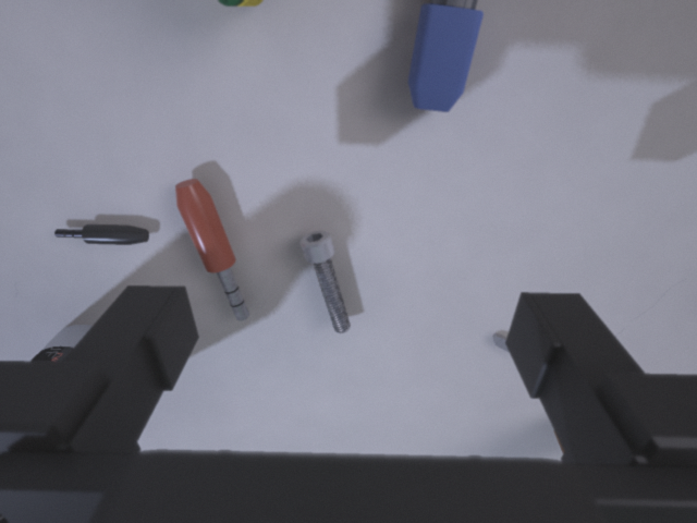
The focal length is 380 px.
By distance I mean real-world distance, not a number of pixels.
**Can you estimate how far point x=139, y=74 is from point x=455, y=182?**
That's roughly 11.4 cm.

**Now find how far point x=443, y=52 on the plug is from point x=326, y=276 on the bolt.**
I get 8.8 cm.

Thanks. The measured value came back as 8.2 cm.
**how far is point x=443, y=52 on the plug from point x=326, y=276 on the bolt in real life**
It comes to 8.2 cm.

